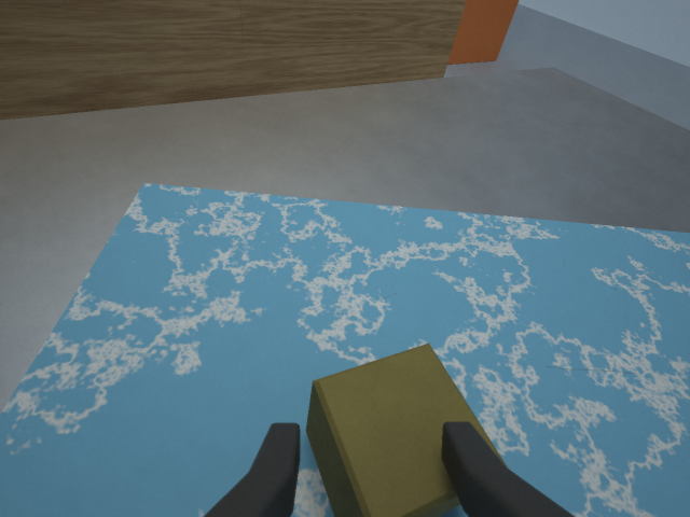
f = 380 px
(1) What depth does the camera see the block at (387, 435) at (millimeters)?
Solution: 103
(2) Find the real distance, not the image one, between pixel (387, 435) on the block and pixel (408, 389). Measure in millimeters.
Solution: 16
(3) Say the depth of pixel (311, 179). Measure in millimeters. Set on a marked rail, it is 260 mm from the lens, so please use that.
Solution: 260
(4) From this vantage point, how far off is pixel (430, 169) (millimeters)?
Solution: 289
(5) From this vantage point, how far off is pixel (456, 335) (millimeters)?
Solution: 182
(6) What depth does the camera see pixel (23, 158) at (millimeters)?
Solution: 236
